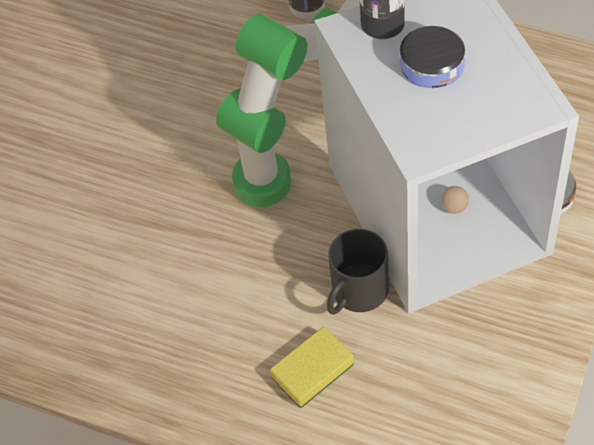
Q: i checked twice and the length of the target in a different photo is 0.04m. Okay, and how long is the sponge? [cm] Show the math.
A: Depth ≈ 157.9 cm
Endpoints: (283, 390), (341, 342)
Apparent size = √((341 − 283)² + (390 − 342)²) = 75 px
Focal length ≈ 1140 px
Real size = depth × apparent size / focal length = 157.9 × 75 / 1140 = 10.4 cm
